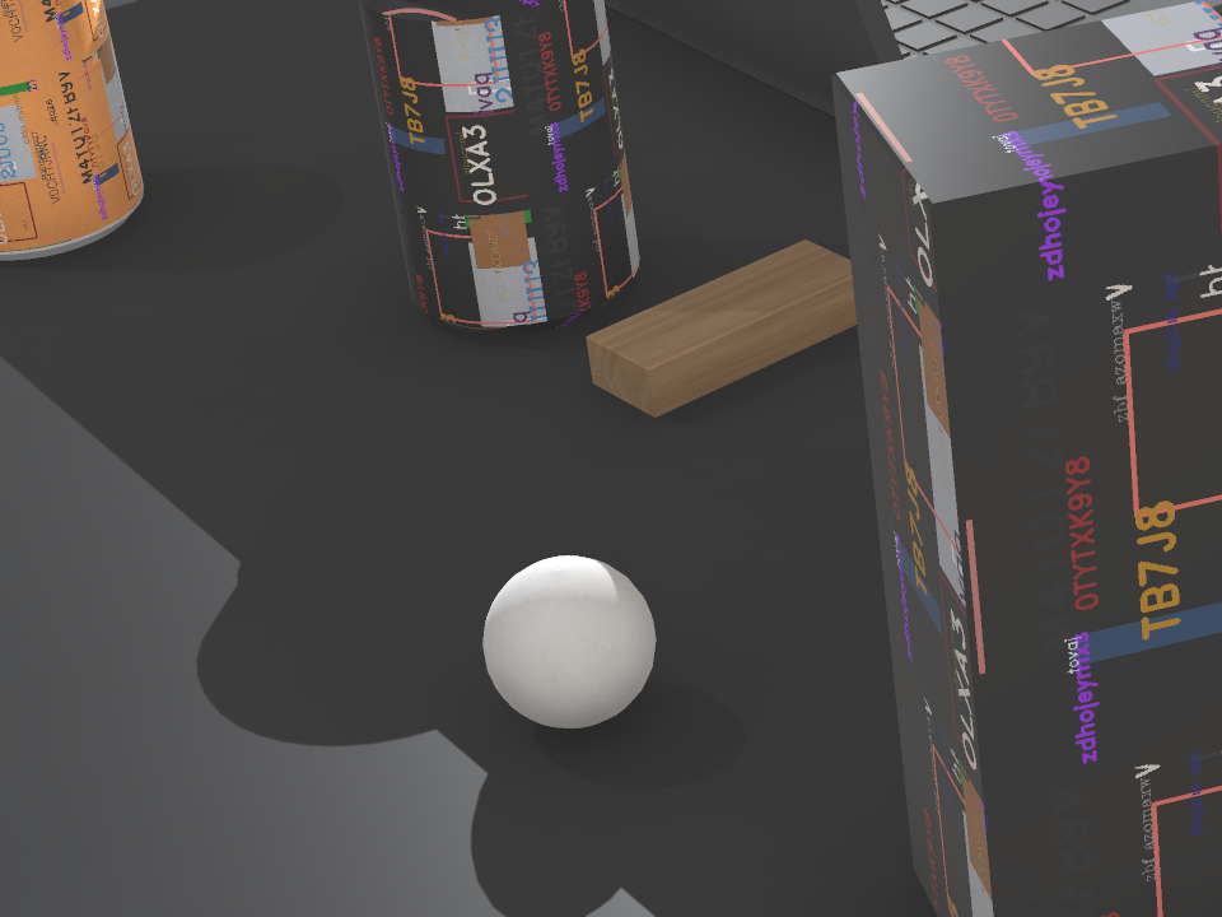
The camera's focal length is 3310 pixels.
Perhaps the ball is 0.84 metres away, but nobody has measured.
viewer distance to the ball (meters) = 0.746
